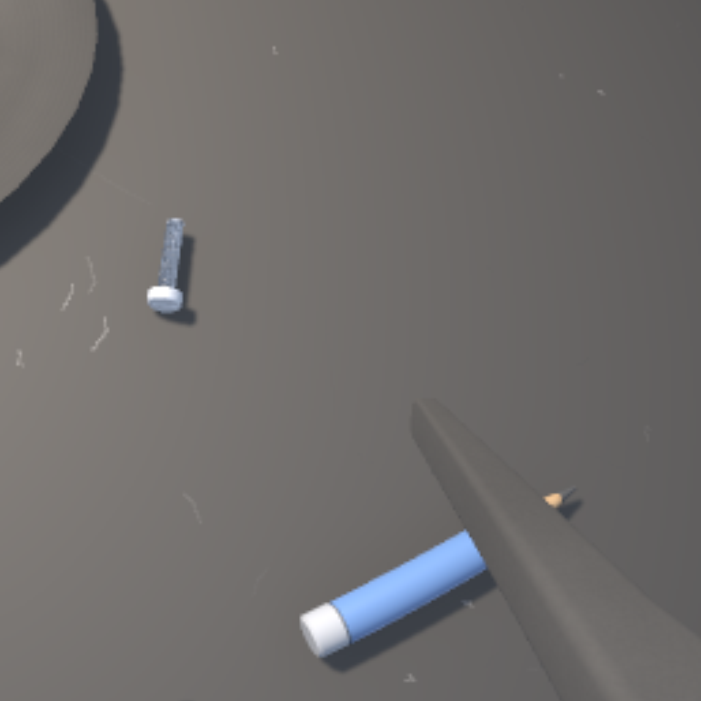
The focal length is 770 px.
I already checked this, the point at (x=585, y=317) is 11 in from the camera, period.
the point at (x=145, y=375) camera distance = 9 in
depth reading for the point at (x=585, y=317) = 11 in
